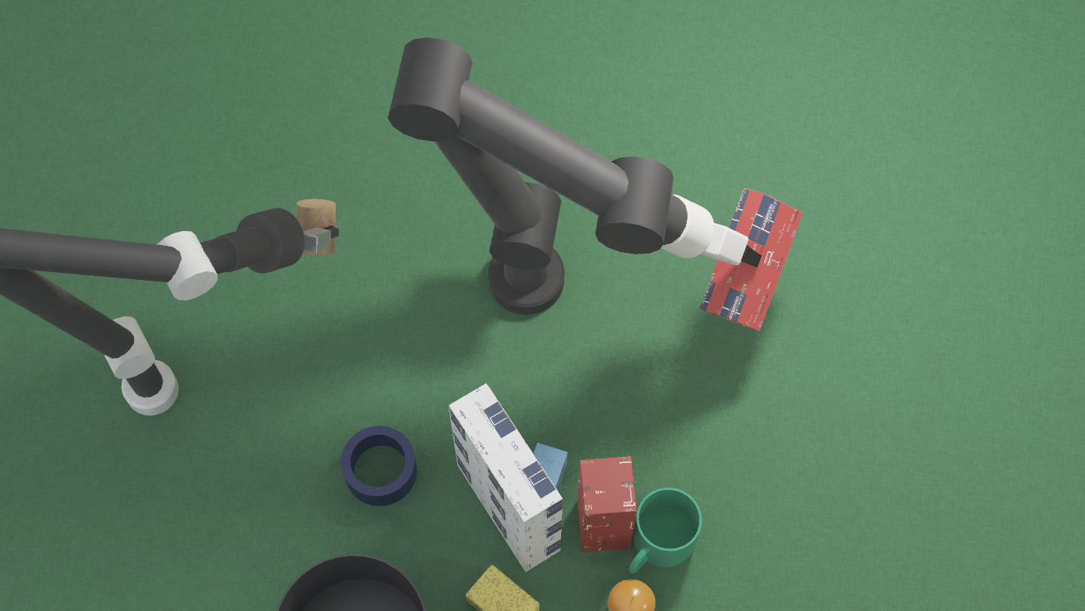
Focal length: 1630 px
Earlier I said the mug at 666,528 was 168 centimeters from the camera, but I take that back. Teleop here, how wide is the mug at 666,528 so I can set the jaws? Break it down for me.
Distance from the camera ≈ 226.2 cm
Edges: (634, 528), (697, 535)
Span in pixels = √((697 - 634)² + (535 - 528)²) = 63 px
Actual span = distance from the camera · span in pixels / focal length = 226.2 · 63 / 1630 = 8.7 cm
